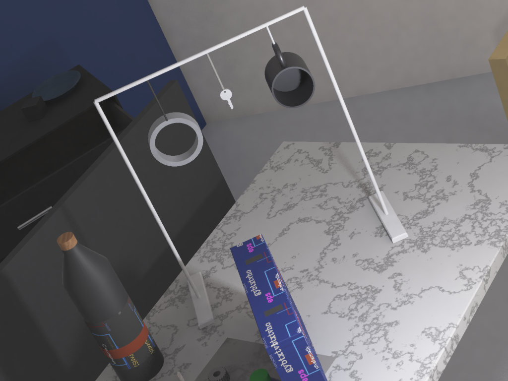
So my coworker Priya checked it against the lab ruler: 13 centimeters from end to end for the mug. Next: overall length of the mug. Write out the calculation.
Physical size = 13.0 cm (given)
Answer: 13.0 cm
